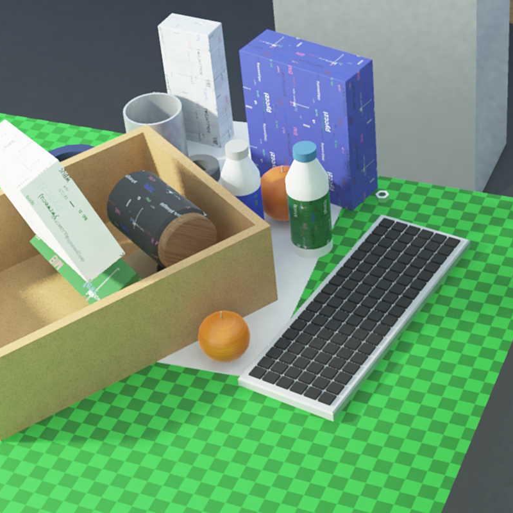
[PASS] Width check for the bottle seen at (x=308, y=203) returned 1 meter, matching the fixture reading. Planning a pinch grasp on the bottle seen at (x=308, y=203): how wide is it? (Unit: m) It looks closer to 0.05 meters, so I'd double-check that 1 meter.
